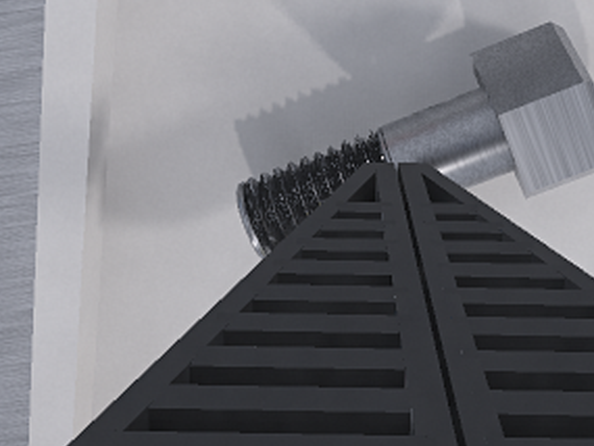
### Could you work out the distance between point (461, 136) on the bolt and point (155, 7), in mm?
I'd say 58 millimeters.

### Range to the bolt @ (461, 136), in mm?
152 millimeters.

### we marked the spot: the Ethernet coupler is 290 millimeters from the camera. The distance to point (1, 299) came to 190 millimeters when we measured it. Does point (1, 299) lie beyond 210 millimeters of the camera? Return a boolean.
false

